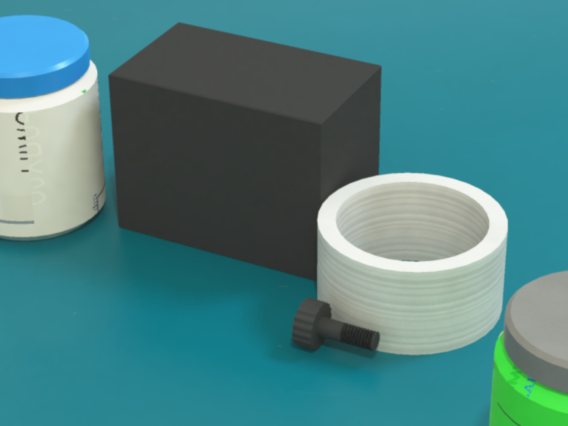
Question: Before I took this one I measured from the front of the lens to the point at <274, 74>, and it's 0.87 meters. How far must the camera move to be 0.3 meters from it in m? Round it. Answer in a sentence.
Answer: That comes to 0.57 meters.

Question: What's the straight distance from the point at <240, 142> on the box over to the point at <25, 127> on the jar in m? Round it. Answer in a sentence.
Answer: It comes to 0.11 meters.

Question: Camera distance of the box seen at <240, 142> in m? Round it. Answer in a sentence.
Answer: The camera is 0.85 meters from the box seen at <240, 142>.

